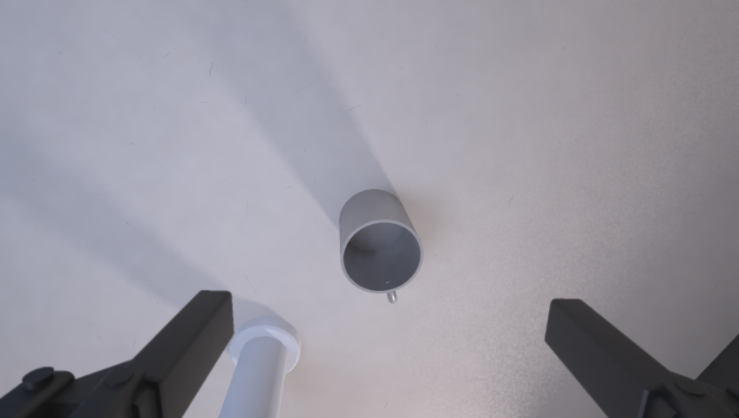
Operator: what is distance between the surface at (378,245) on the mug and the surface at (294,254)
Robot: I get 10.3 centimeters.
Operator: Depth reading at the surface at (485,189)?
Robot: I'd estimate 42.6 centimeters.
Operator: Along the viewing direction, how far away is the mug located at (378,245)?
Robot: Maybe 43.6 centimeters.
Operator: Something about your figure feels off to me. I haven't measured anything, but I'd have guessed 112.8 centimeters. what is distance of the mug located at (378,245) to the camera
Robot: Around 43.6 centimeters.
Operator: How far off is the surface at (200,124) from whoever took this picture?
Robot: 36.9 centimeters from the camera.
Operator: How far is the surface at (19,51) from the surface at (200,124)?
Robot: Estimated: 16.6 centimeters.
